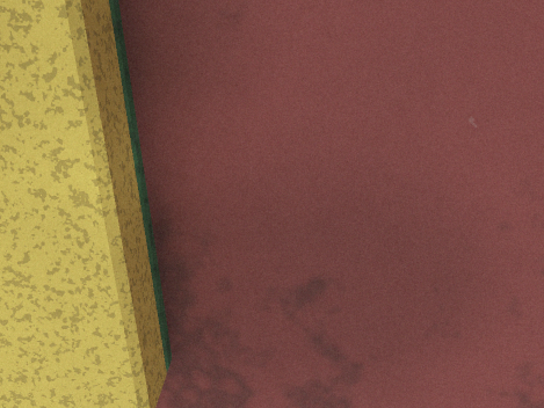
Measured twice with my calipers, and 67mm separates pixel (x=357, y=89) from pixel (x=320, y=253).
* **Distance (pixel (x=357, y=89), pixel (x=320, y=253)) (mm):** 67
